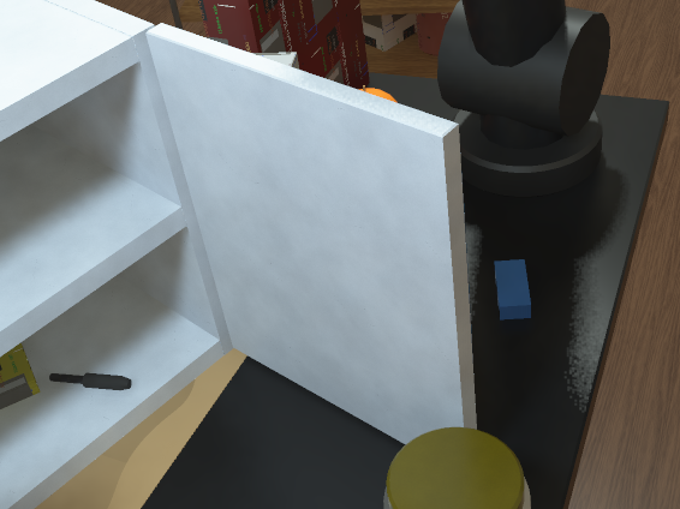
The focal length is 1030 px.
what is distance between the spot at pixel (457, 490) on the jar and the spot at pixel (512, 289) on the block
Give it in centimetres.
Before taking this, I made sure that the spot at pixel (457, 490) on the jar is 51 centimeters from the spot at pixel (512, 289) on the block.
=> It comes to 51 centimeters.
